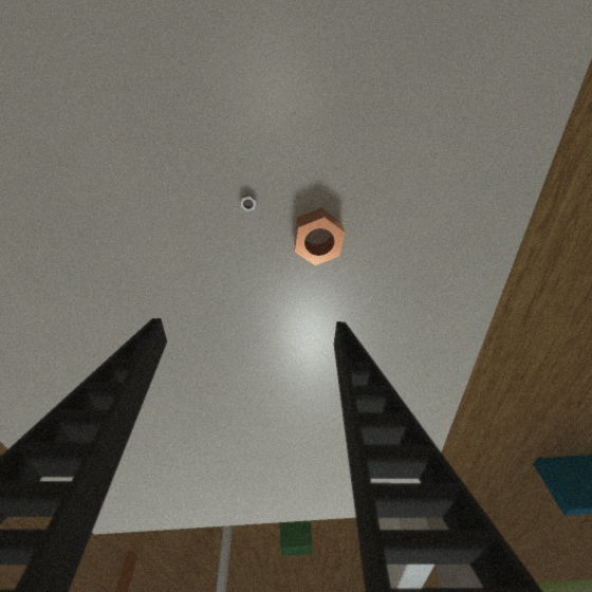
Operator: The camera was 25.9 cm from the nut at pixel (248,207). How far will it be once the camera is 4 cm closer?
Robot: 21.9 cm
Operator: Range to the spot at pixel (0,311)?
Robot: About 31.1 cm
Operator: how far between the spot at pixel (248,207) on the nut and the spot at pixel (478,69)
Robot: About 17.6 cm
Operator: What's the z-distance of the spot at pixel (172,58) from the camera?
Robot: About 20.5 cm
